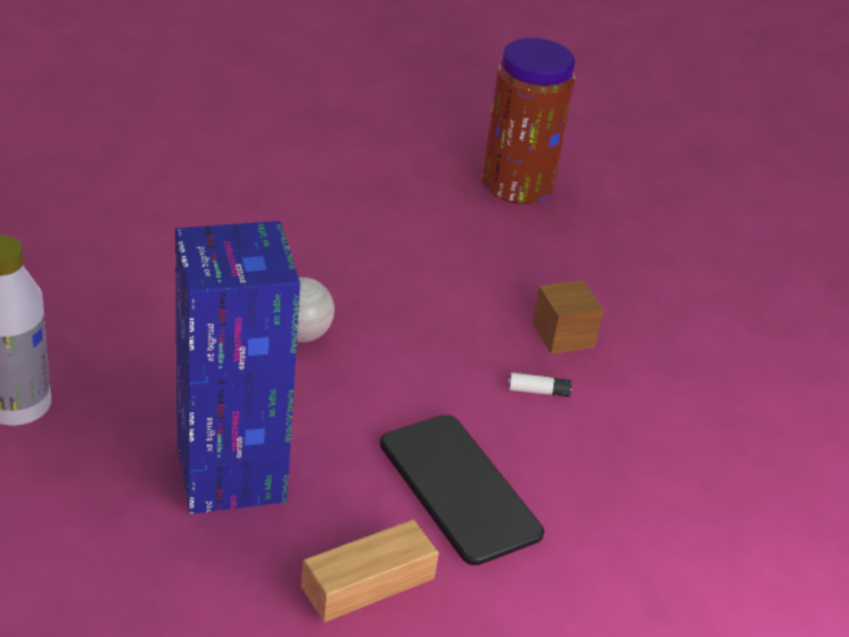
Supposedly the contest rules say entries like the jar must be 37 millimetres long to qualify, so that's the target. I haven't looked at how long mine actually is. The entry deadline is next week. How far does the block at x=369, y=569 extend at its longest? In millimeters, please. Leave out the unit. 92
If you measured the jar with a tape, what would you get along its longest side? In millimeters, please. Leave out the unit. 156
